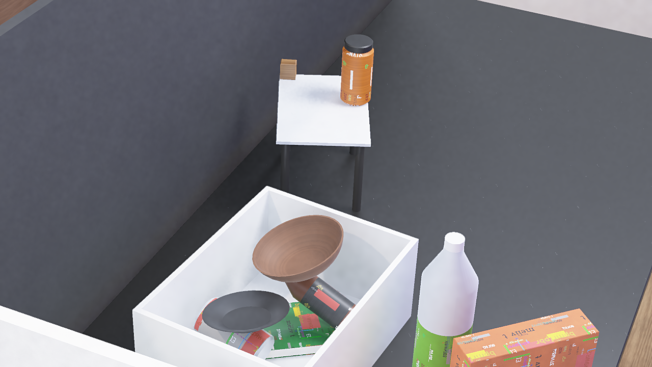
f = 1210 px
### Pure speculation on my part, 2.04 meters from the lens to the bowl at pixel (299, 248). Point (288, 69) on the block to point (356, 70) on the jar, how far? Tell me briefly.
Around 0.18 meters.

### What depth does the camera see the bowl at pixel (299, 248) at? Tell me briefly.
I'd estimate 2.08 meters.

